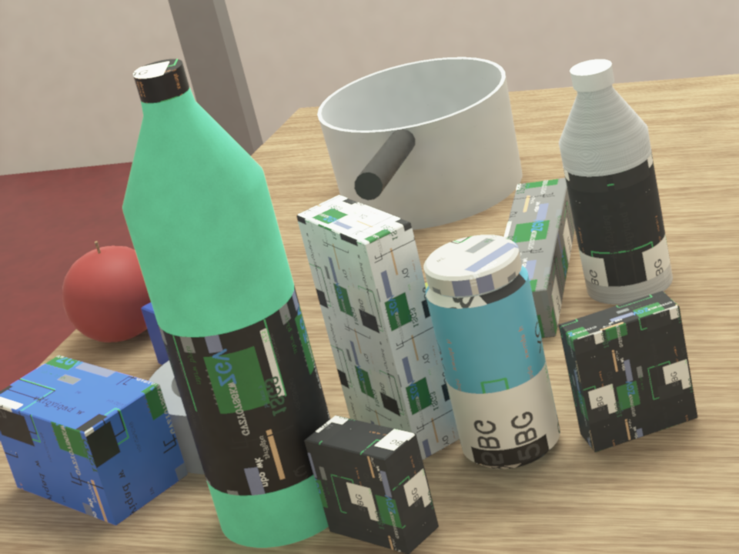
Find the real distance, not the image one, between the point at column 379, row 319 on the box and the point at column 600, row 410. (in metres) 0.153 m
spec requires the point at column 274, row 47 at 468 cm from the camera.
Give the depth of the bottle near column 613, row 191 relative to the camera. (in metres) 1.257 m
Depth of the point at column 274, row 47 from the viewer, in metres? 4.289 m
